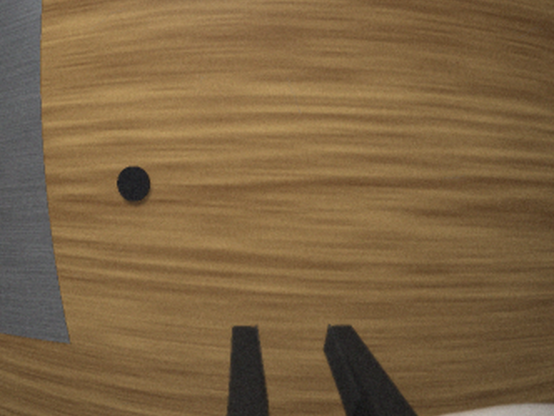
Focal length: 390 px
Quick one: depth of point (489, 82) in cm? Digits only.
19.5
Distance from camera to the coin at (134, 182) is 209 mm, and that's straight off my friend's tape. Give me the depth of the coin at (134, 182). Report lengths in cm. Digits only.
20.9
